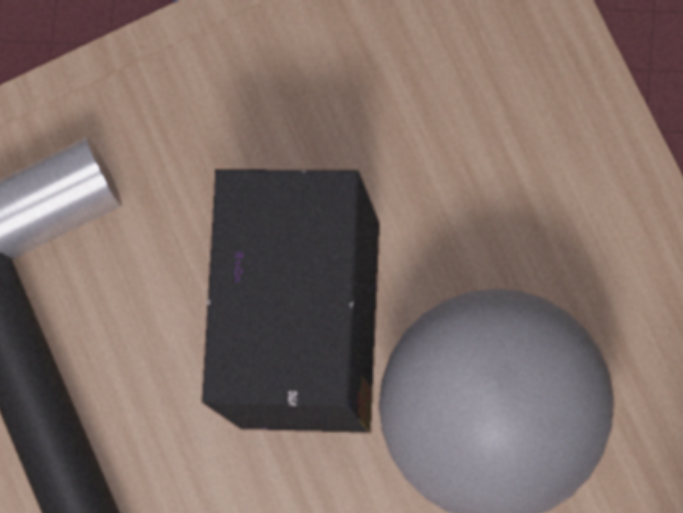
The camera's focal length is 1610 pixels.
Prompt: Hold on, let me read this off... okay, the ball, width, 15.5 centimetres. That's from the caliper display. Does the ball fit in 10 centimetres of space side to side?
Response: No

